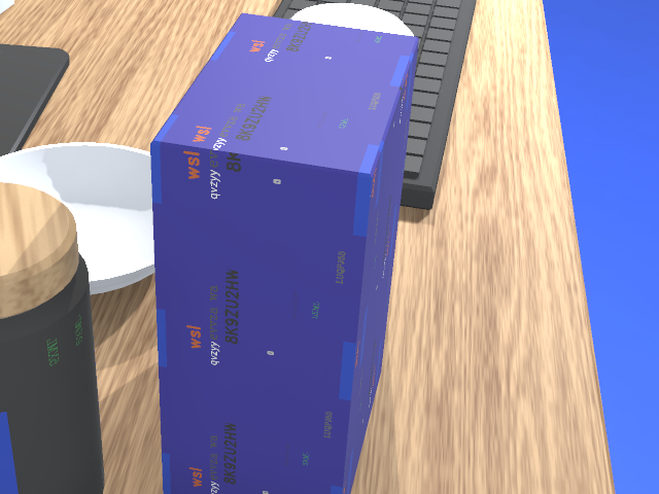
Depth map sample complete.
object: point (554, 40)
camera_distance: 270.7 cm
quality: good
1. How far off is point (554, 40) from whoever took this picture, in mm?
2707 mm
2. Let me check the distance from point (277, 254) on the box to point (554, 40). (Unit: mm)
2501 mm
